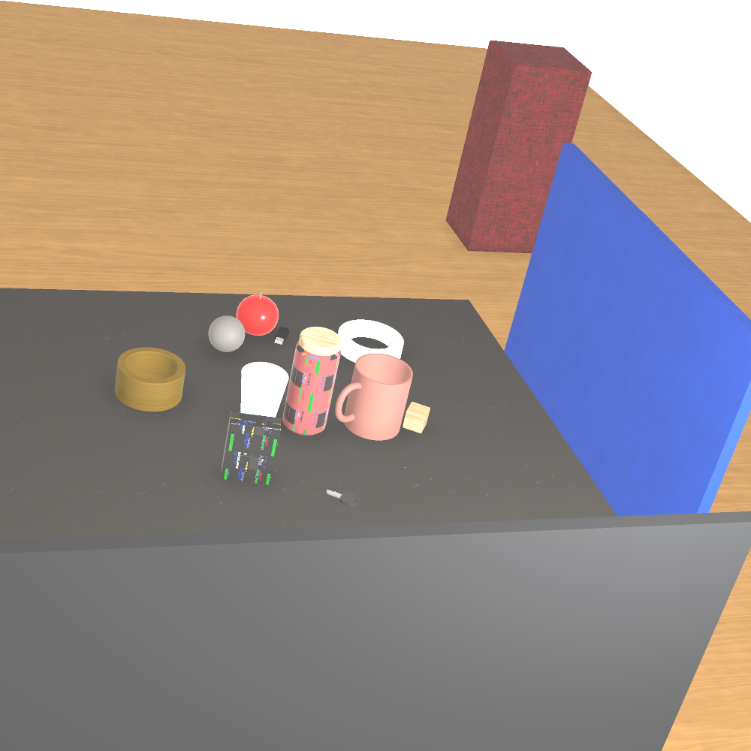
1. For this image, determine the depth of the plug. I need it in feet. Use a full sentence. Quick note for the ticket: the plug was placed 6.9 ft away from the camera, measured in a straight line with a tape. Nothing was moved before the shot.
In camera coordinates, the plug has a depth of 6.9 ft.
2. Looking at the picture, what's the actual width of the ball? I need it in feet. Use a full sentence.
The true width of the ball is 0.2 ft.
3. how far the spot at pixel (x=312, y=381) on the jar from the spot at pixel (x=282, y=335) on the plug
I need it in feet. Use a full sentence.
The segment joining the spot at pixel (x=312, y=381) on the jar and the spot at pixel (x=282, y=335) on the plug has a length of 0.9 ft.
